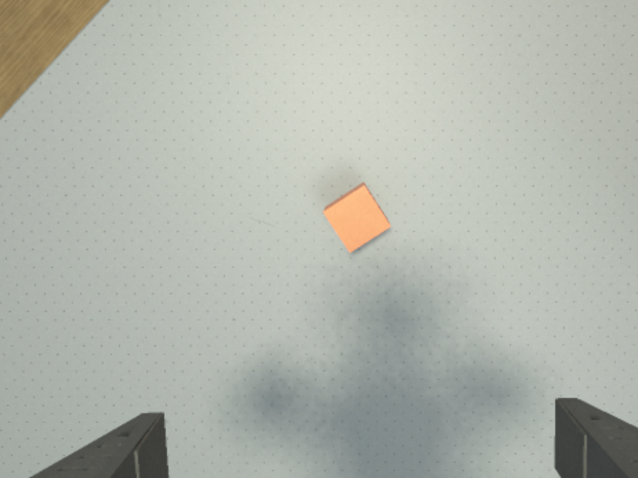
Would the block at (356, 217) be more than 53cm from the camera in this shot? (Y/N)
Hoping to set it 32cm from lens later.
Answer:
N.
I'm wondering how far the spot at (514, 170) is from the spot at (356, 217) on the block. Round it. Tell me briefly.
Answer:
~13cm
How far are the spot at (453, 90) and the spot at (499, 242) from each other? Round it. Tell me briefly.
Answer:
The distance is about 12cm.
